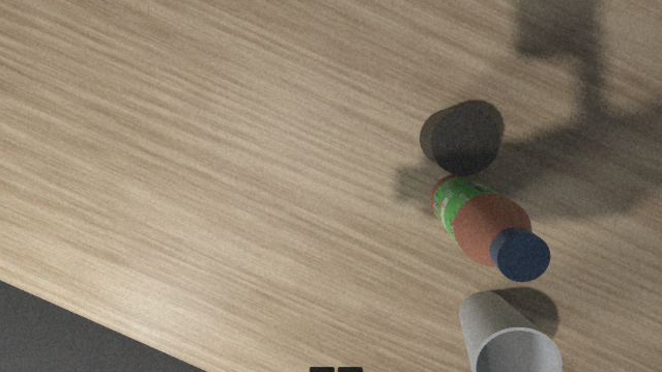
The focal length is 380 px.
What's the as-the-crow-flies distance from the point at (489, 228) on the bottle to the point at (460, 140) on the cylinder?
89mm

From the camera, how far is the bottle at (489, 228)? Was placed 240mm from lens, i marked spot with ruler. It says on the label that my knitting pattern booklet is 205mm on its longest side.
240mm

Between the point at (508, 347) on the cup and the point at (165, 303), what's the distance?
354mm

